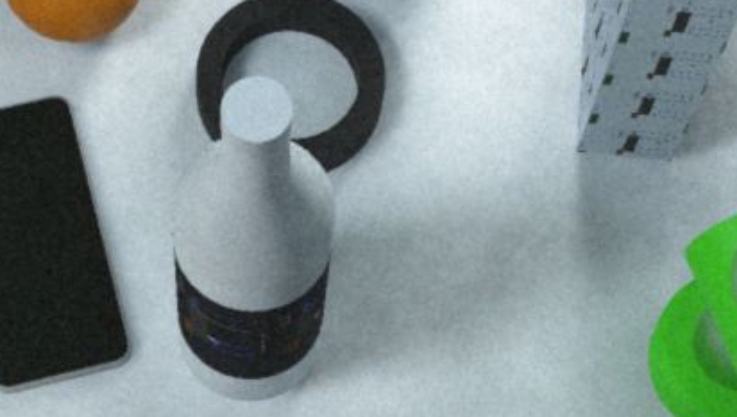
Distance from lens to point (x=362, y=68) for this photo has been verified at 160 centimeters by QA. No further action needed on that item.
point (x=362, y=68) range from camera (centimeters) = 160
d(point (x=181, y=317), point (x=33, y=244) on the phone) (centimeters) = 14.8
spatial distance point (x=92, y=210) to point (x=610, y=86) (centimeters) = 35.6
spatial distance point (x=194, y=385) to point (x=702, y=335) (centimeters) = 33.1
